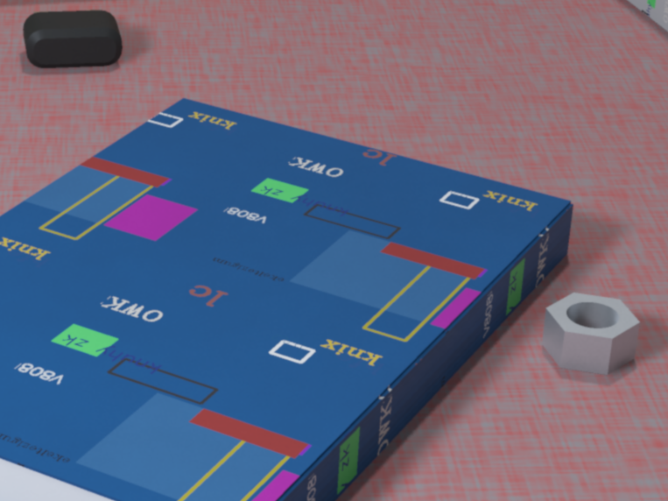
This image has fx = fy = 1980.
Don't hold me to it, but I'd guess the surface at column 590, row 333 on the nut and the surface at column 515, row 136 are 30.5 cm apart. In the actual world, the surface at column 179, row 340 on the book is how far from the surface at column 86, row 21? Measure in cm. Estimated: 26.4 cm.
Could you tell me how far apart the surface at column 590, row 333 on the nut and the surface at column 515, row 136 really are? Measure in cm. That's roughly 17.5 cm.
